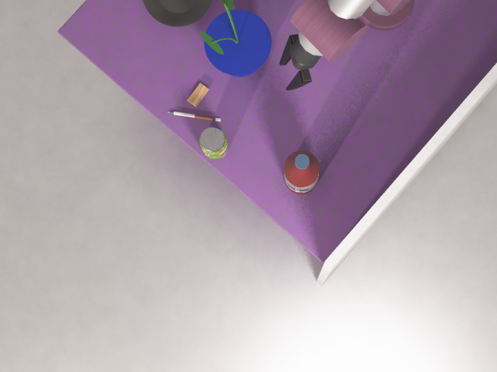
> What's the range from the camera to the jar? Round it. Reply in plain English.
It's about 302 cm away.
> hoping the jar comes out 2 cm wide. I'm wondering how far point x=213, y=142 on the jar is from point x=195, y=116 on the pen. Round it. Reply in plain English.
About 14 cm, straight-line.
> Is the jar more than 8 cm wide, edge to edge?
No
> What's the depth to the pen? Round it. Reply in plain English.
I'd say 314 cm.
